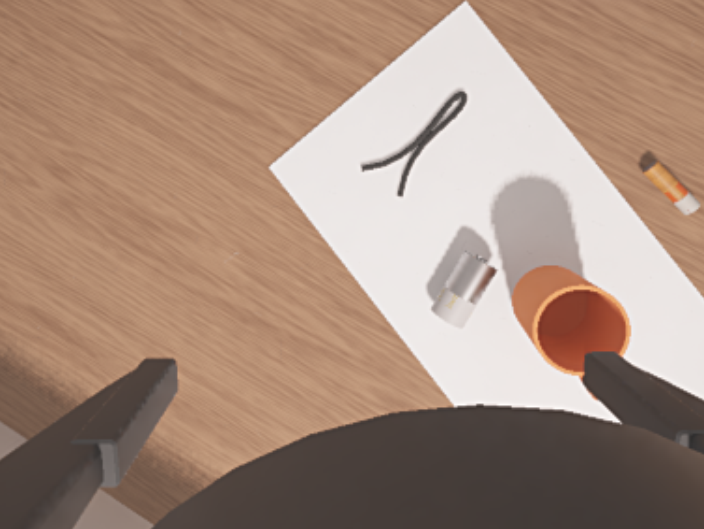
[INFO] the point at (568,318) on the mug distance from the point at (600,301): 49 mm
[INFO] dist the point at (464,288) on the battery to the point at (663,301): 175 mm
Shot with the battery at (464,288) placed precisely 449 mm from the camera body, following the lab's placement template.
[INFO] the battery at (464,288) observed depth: 449 mm
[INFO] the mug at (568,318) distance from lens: 469 mm
